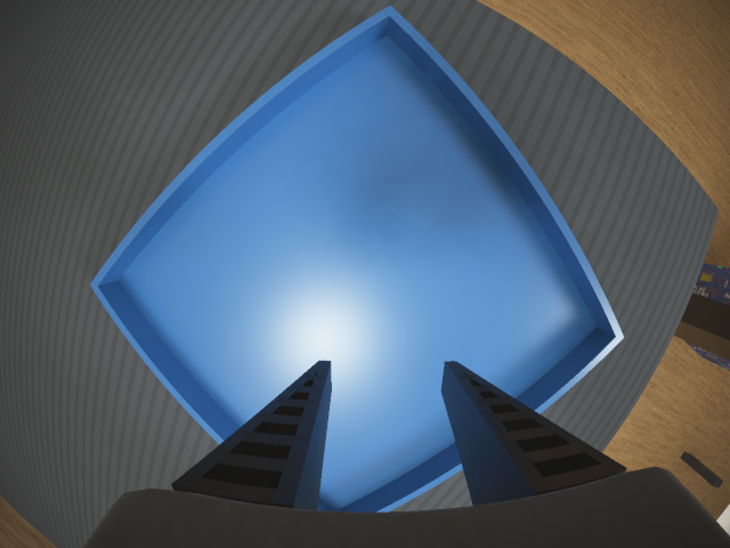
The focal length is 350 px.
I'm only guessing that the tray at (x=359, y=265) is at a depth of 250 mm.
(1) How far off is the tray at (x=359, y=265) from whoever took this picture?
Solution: I'd estimate 218 mm.
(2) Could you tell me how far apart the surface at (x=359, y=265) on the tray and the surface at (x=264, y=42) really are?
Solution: I get 171 mm.
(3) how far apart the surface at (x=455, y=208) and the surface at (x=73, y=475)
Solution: I get 503 mm.
